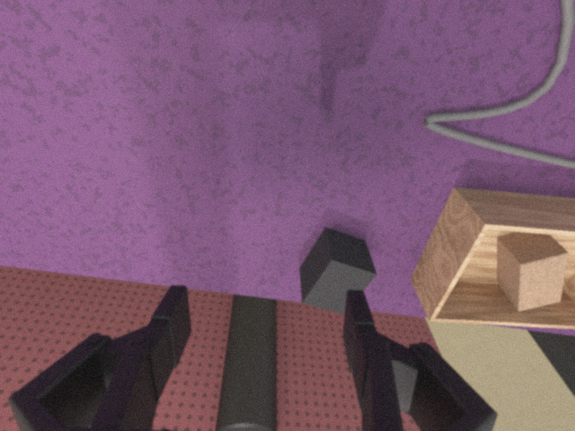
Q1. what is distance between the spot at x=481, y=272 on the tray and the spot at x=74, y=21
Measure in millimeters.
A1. Approximately 361 mm

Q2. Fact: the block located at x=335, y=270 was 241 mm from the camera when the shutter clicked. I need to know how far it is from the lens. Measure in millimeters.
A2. 241 mm

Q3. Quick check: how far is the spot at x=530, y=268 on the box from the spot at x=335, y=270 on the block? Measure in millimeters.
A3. Approximately 147 mm

